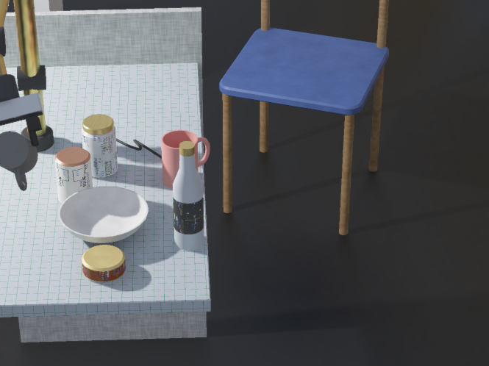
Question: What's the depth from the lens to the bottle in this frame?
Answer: 2.74 m

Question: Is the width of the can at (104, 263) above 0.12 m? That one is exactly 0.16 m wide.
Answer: yes

